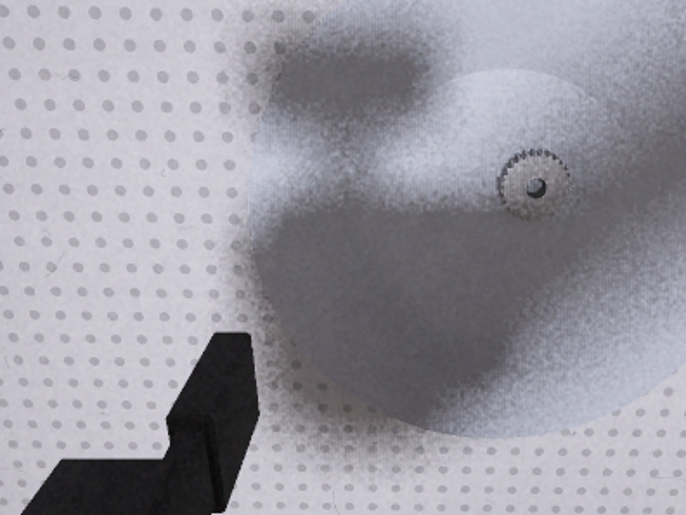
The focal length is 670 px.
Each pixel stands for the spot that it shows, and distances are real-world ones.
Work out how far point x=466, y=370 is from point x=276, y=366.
71 millimeters
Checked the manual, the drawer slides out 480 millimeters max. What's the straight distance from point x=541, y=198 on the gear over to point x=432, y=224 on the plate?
37 millimeters
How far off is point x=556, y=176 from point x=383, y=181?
56 millimeters
